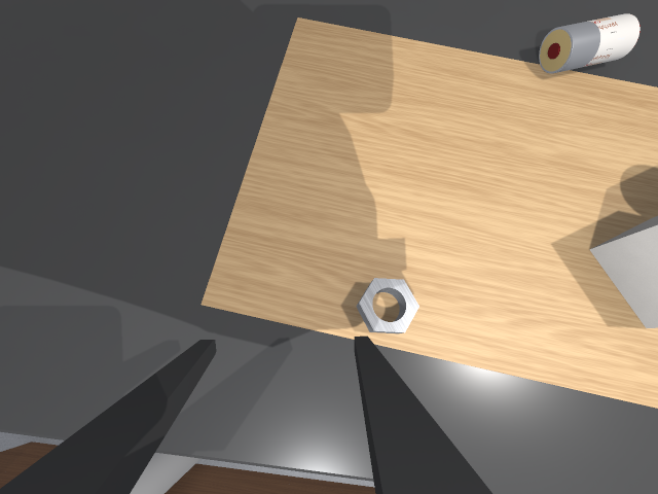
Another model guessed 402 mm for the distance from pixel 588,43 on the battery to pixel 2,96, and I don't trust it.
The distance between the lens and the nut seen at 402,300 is 201 mm.
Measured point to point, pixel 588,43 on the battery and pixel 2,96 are 459 mm apart.
